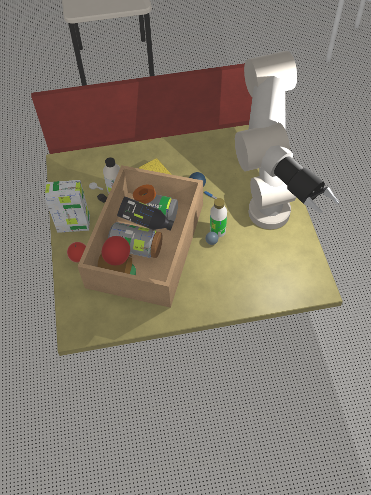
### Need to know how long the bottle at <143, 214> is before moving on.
approximately 0.5 ft

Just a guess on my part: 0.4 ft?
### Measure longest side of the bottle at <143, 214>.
approximately 0.5 ft

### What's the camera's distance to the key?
approximately 6 ft

